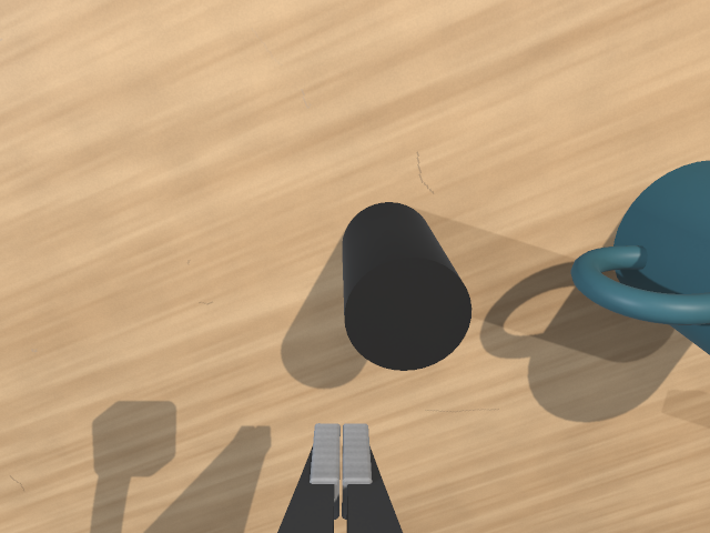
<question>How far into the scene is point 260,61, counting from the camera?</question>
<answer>17.8 cm</answer>
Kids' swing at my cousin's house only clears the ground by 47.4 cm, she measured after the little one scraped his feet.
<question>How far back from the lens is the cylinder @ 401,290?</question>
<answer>14.4 cm</answer>
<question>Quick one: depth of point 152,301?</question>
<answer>21.5 cm</answer>
